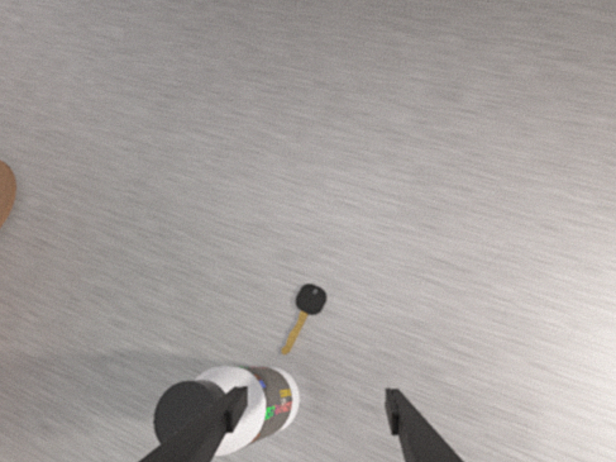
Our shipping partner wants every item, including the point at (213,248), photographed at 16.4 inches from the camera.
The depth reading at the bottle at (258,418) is 8.1 inches.
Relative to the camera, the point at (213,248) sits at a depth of 12.8 inches.
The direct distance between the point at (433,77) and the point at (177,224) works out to 9.4 inches.
